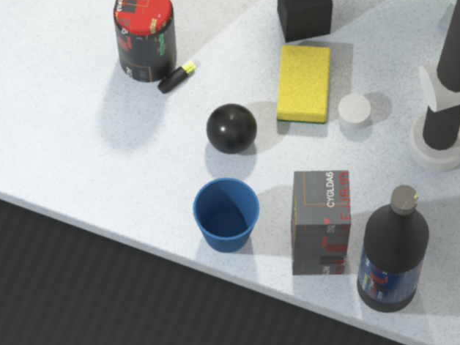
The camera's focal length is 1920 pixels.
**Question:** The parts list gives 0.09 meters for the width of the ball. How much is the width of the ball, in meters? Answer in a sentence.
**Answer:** The stated value is 0.09 m.

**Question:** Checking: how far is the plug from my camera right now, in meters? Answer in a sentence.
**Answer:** It's 3.51 m away.

